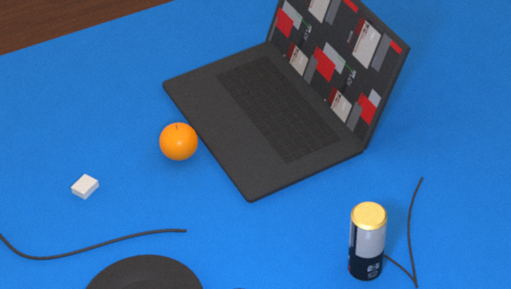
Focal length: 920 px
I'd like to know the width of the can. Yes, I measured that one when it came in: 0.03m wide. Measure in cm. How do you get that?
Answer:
Real size = 3.0 cm, as given
No estimate is needed, so the answer is 3.0 cm.
